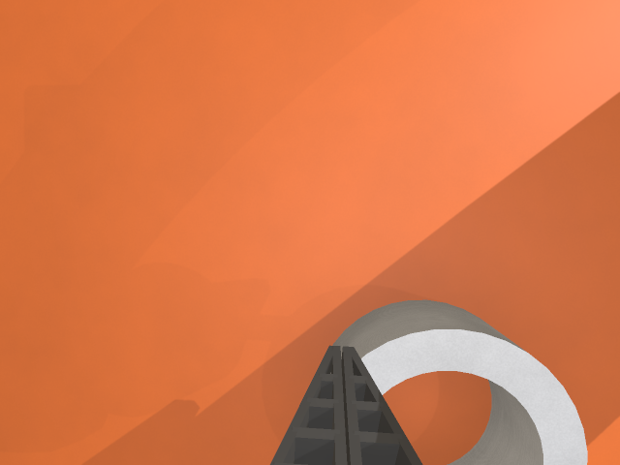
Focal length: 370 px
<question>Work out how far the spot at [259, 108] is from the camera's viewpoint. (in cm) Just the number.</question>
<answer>19.4</answer>
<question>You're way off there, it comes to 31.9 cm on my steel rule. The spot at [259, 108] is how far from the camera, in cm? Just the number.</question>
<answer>31.9</answer>
